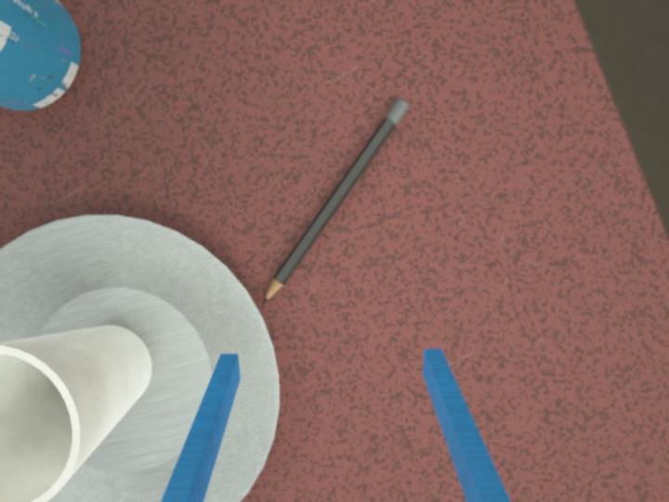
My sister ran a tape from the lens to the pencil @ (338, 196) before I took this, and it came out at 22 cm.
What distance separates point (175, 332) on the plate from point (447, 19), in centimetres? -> Straight line: 19.5 cm.
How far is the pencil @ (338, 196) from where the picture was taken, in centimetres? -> I'll go with the given 22 cm.
